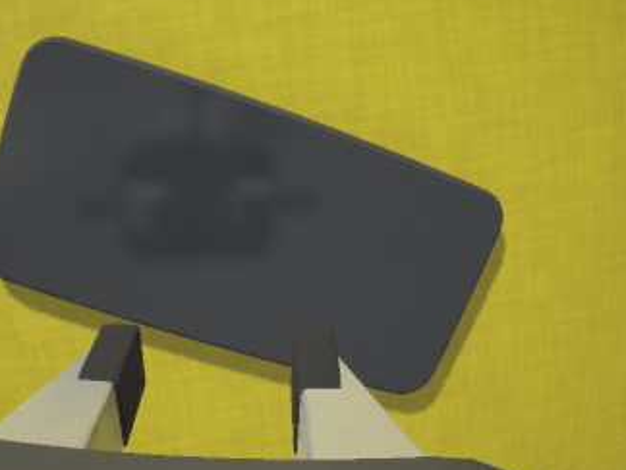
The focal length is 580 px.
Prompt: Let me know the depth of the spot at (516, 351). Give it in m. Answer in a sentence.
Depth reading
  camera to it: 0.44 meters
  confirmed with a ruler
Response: The range from the camera to the spot at (516, 351) is 0.44 meters.

